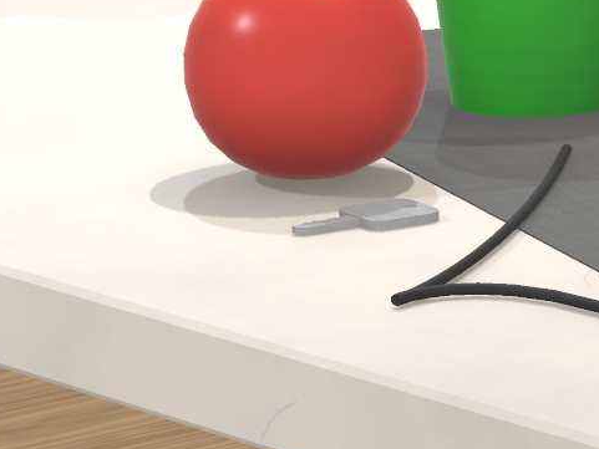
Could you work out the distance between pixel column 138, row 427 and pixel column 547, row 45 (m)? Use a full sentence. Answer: Taking depth into account, pixel column 138, row 427 and pixel column 547, row 45 are 3.37 m apart.
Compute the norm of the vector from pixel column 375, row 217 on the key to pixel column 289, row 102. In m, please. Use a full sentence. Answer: The vector from pixel column 375, row 217 on the key to pixel column 289, row 102 has a length of 0.05 m.
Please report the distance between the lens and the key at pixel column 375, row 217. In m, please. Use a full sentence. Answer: The distance from the camera to the key at pixel column 375, row 217 is 1.65 m.
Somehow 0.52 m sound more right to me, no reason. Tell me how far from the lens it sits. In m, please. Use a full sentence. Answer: Along the camera's viewing axis, the key at pixel column 375, row 217 is 1.65 m out.
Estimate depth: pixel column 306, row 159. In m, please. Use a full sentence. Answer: The depth at pixel column 306, row 159 is 1.69 m.
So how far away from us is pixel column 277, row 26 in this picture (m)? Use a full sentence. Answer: The camera sees pixel column 277, row 26 at a depth of 1.67 m.
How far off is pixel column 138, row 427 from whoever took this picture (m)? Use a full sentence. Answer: Measured from the camera, pixel column 138, row 427 is 5.13 m away.
